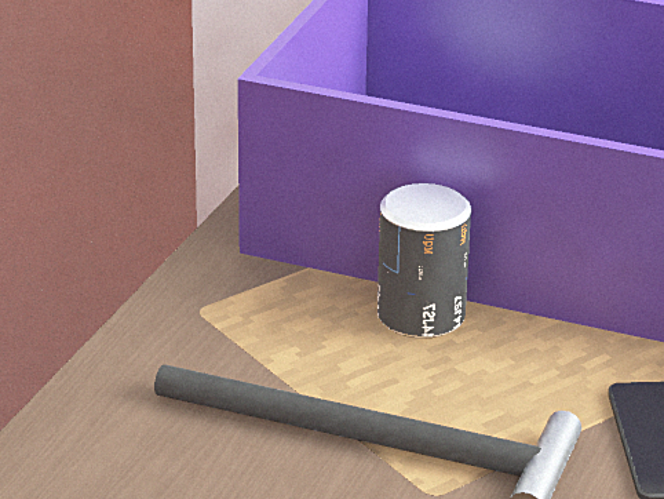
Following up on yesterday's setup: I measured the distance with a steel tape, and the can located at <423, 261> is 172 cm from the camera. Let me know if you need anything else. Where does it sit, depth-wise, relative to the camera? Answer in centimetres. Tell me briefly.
Seen from the camera, the can located at <423, 261> lies at a depth of 172 cm.
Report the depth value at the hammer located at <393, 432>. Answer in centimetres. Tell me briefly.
The camera is separated from the hammer located at <393, 432> by 161 cm.
